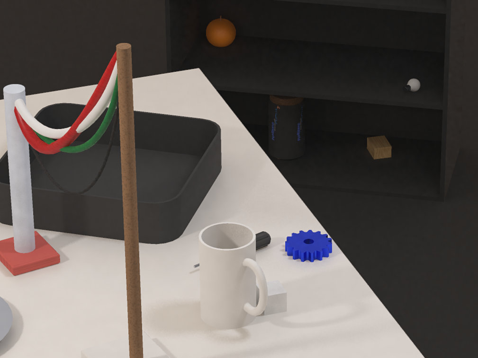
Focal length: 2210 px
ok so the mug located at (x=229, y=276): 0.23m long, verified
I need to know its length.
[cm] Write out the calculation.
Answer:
Actual size ≈ 23.0 cm (given)
So the length is 23.0 cm.
